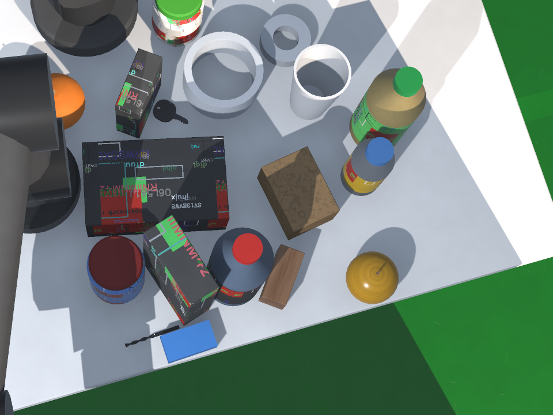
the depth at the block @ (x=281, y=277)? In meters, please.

I'd estimate 1.295 m.

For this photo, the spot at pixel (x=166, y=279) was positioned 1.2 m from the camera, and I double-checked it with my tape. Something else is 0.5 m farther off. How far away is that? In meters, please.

That comes to 1.7 m.

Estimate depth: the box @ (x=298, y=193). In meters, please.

Depth: 1.303 m.

